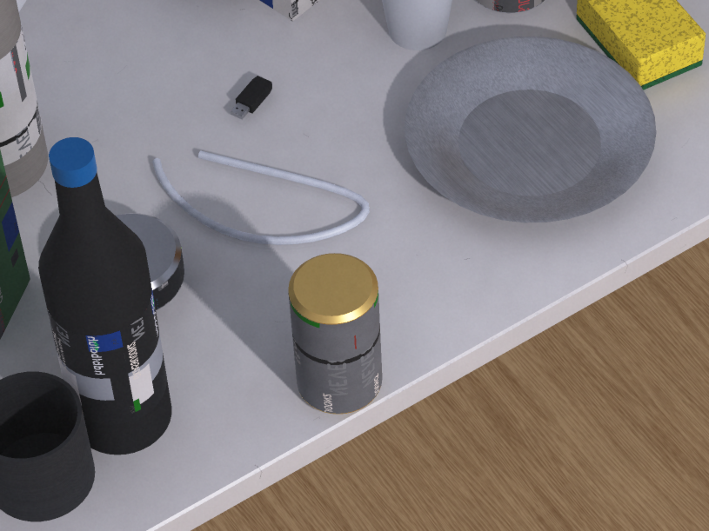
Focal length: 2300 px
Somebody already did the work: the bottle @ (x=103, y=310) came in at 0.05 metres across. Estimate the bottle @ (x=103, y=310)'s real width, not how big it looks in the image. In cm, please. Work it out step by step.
Real size ≈ 5.0 cm, as given
So the width is 5.0 cm.
